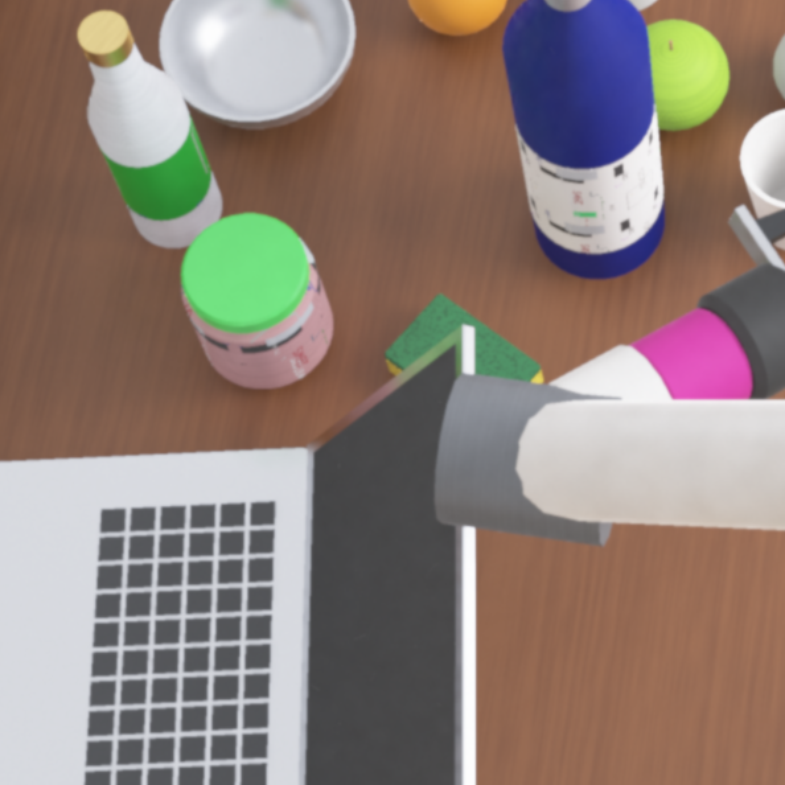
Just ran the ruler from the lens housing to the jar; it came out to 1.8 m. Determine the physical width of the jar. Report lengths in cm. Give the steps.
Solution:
Distance ≈ 180.0 cm (your figure)
Edges: (192, 323), (319, 278)
Span in the image = √((319 − 192)² + (323 − 278)²) = 135 px
Focal length ≈ 2840 px
Actual span = distance × span in the image ÷ focal length = 180.0 × 135 ÷ 2840 = 8.6 cm
